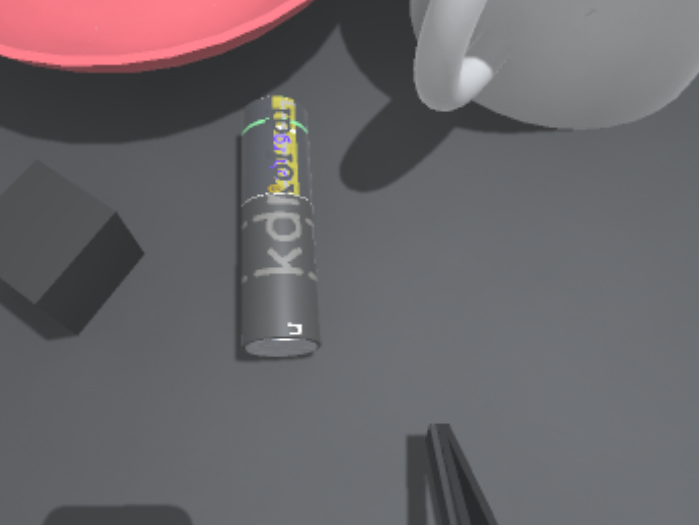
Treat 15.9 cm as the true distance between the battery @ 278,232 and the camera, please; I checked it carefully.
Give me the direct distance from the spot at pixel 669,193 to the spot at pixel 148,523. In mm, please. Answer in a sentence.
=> It comes to 169 mm.
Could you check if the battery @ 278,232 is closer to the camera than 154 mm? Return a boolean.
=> false
